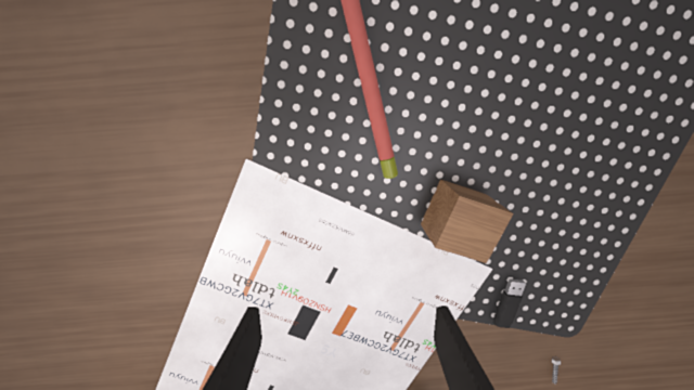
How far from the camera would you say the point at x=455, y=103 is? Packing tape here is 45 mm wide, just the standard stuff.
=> 211 mm
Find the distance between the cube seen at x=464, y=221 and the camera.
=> 198 mm
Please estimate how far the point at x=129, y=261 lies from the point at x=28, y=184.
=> 85 mm
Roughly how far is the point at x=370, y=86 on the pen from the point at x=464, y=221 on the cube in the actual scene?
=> 104 mm
